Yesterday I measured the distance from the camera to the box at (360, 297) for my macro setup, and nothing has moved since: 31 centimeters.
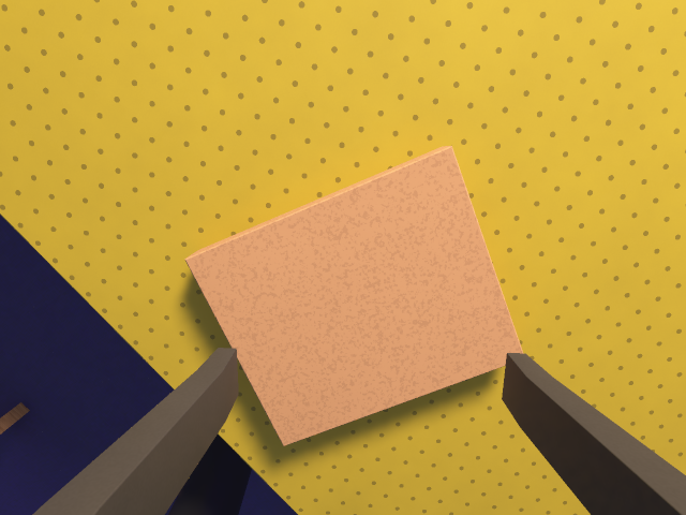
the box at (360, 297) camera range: 31 centimeters
